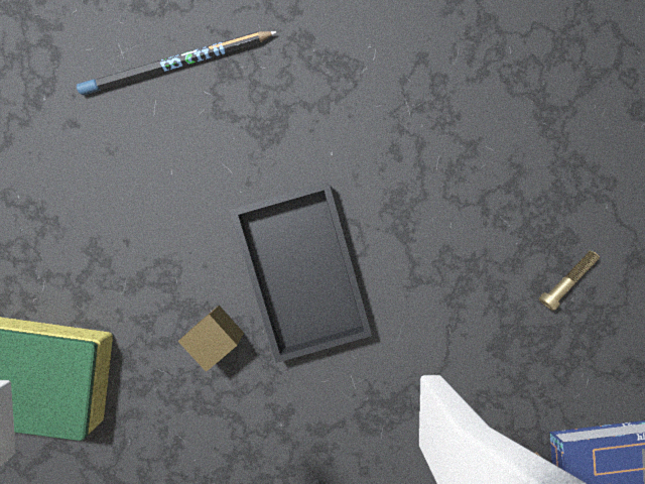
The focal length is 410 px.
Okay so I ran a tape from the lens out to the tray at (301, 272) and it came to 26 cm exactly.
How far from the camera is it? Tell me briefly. The depth of the tray at (301, 272) is 26 cm.
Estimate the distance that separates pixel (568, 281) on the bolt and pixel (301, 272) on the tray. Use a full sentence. Measured point to point, pixel (568, 281) on the bolt and pixel (301, 272) on the tray are 16.9 cm apart.
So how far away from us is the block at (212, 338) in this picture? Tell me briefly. The block at (212, 338) sits 24 cm from the camera.
